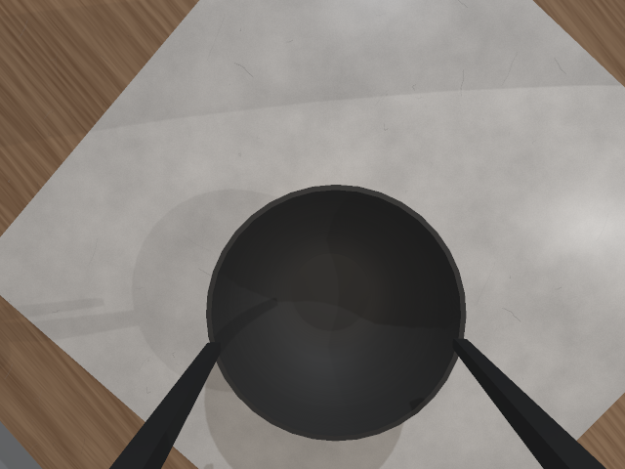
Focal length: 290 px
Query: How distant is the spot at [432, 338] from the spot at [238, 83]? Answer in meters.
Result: 0.222 meters
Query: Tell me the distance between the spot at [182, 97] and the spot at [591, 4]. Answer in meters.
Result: 0.305 meters
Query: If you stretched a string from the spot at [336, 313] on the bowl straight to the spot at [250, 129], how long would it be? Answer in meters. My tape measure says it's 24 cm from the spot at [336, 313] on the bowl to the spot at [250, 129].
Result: 0.24 meters
